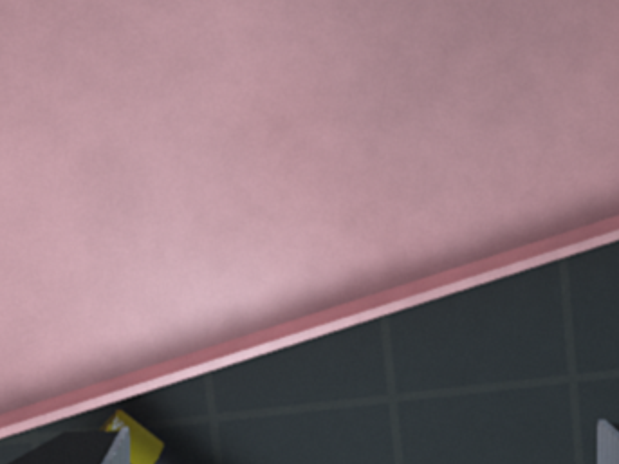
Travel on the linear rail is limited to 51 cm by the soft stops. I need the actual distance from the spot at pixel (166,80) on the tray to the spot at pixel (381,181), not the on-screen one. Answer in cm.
Approx. 6 cm

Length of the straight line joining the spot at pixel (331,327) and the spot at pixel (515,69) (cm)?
Approx. 7.9 cm

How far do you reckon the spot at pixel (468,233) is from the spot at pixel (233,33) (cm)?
Approx. 7.8 cm

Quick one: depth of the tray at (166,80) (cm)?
Approx. 19.8 cm

